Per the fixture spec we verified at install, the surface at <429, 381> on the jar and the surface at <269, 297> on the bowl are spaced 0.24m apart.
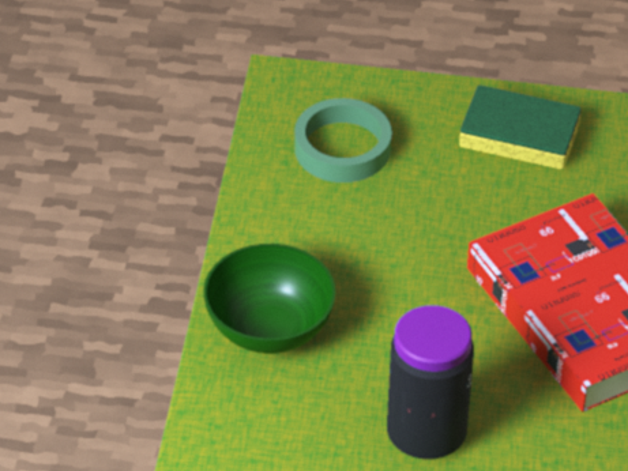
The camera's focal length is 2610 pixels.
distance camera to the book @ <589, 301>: 2.21m
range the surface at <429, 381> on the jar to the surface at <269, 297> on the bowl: 0.24m
